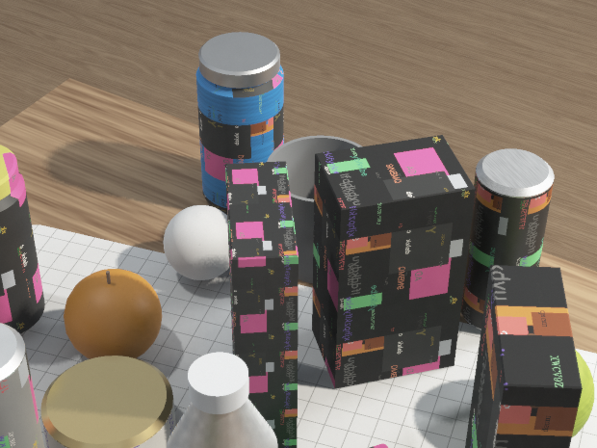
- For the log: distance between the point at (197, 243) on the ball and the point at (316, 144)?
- About 4.7 in
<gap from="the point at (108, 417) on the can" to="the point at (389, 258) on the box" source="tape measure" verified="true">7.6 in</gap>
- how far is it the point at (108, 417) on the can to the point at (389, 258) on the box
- 7.6 in
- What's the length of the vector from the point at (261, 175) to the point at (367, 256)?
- About 3.3 in
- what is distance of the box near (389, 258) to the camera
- About 28.9 in
